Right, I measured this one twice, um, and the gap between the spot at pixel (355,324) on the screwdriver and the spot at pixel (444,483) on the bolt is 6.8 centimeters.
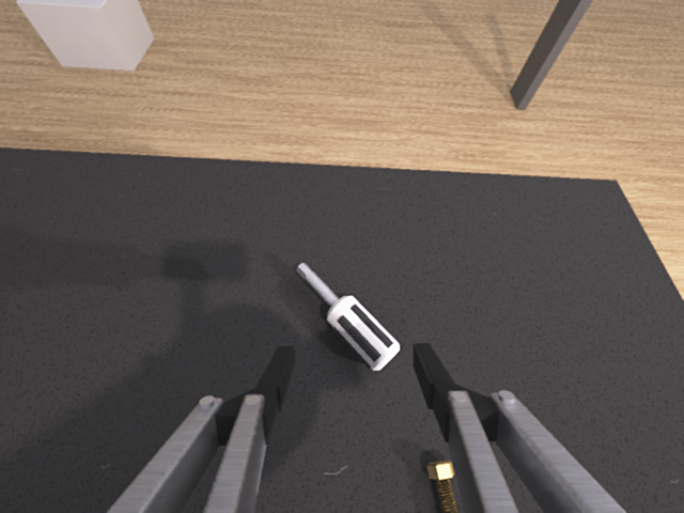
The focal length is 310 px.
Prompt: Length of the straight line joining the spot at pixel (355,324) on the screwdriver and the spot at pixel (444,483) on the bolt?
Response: It's 6.8 centimeters, as stated.

